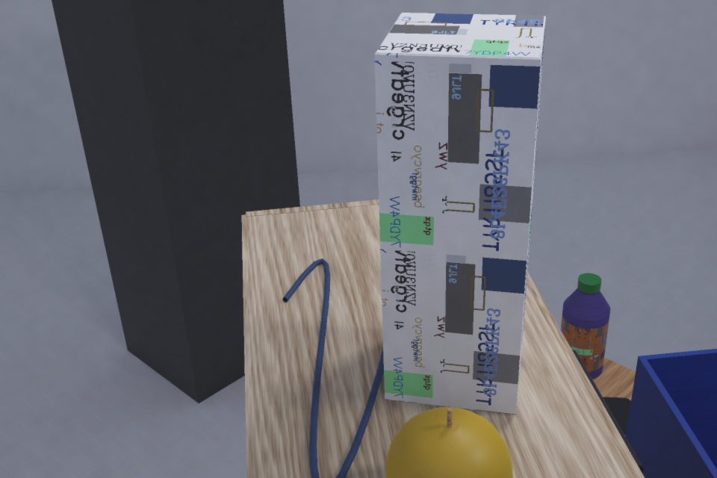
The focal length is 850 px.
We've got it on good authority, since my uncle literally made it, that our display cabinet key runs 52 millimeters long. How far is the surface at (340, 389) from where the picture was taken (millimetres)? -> 517 millimeters
